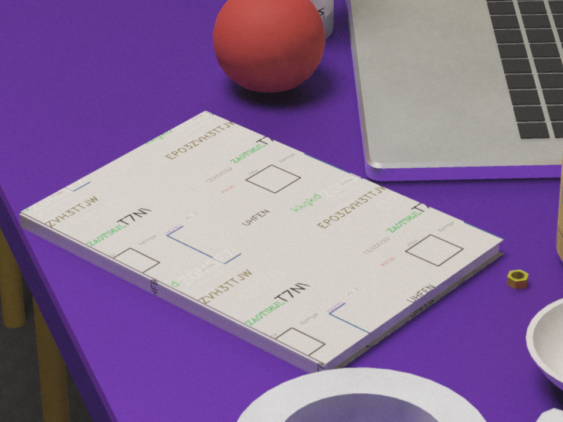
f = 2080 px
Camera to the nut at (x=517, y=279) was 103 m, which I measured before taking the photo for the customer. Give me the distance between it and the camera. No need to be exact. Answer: 103 m can't be right. It looks like about 103 centimetres.
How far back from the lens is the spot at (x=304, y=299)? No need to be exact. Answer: 101 centimetres from the camera.
